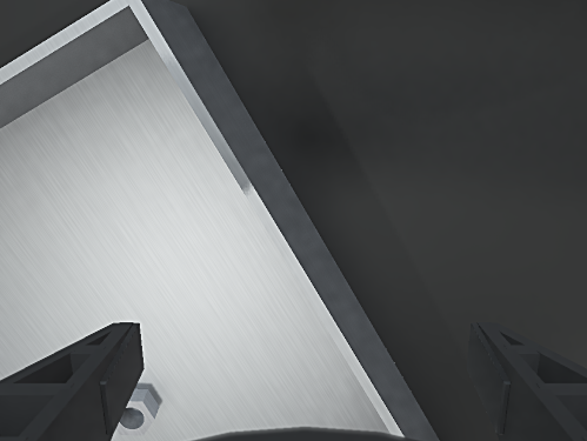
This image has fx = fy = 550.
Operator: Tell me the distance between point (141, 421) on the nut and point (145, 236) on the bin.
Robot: ~9.5cm
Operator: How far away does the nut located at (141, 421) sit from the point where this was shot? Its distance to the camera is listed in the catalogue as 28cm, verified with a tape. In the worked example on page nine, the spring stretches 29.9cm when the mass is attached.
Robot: That's 28cm.
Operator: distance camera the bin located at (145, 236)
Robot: The depth is 25.7cm.
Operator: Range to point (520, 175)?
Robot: It's 24.9cm away.
